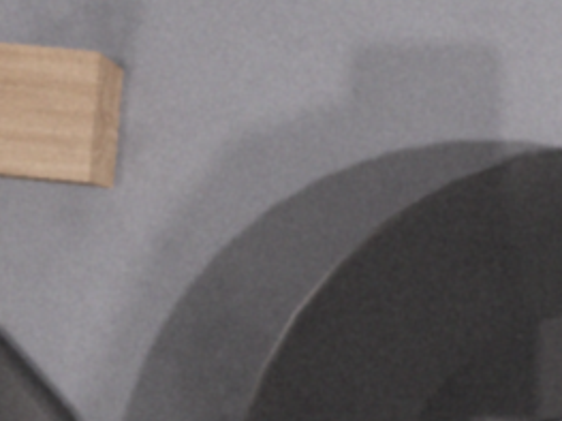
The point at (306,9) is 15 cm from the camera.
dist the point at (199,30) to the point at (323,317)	5.9 cm
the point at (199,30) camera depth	15.2 cm
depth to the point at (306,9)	15 cm
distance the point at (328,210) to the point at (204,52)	3.7 cm
